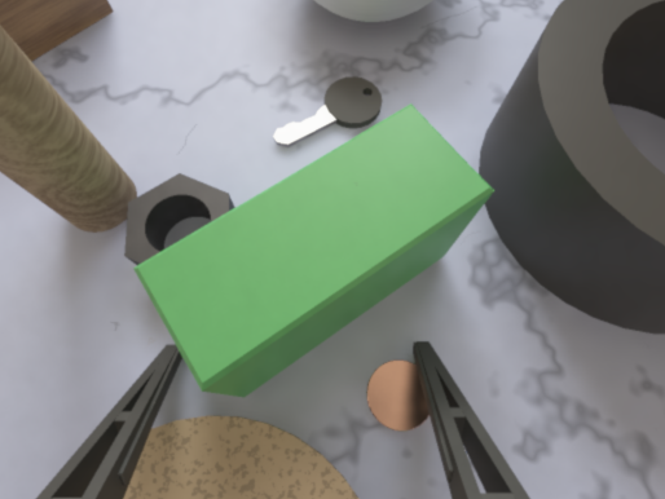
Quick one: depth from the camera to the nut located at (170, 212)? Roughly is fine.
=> about 14 cm
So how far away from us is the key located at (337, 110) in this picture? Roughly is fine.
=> about 16 cm
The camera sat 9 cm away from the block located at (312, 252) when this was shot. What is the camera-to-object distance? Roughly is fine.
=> 9 cm
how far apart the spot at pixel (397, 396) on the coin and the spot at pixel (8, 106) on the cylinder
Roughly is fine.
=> about 12 cm
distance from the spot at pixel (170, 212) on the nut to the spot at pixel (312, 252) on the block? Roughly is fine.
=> about 7 cm
